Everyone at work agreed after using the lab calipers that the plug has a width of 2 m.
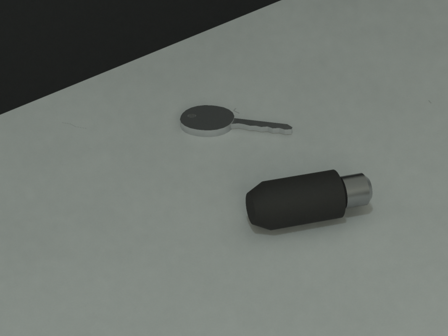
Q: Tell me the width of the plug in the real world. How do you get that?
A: 2 m can't be right, so I'll go by the picture.
Depth ≈ 56.9 cm
Endpoints: (305, 174), (313, 222)
Size in the image = √((313 - 305)² + (222 - 174)²) = 49 px
Focal length ≈ 1380 px
Real size = depth · size in the image / focal length = 56.9 · 49 / 1380 = 2.0 cm
